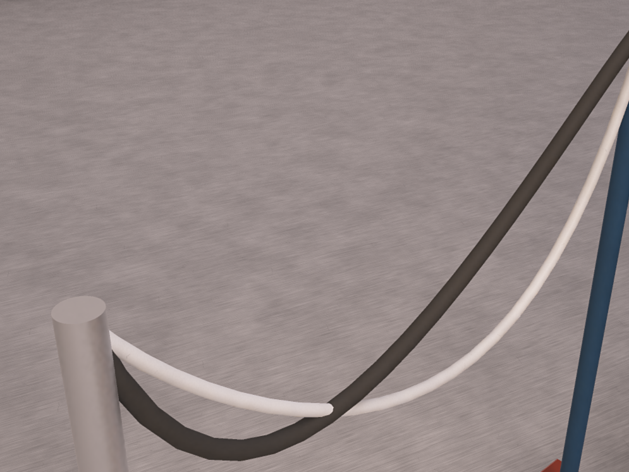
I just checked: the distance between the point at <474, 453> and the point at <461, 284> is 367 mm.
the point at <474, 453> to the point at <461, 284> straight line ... 367 mm
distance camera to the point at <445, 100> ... 1783 mm
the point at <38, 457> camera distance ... 779 mm
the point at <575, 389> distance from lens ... 650 mm
